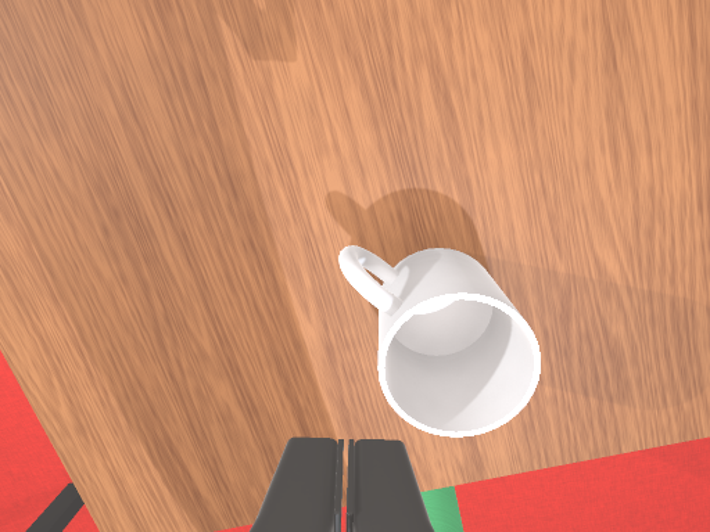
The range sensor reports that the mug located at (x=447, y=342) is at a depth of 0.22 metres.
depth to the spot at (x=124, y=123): 0.202 metres
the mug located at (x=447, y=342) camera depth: 0.22 metres
